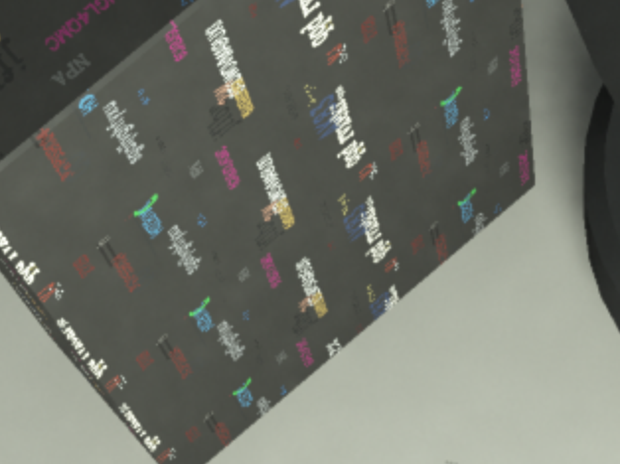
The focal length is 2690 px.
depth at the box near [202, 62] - 0.378 m
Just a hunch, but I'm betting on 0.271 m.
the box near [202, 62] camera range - 0.378 m
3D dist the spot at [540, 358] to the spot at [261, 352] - 0.064 m
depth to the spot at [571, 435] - 0.532 m
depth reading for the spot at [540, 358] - 0.538 m
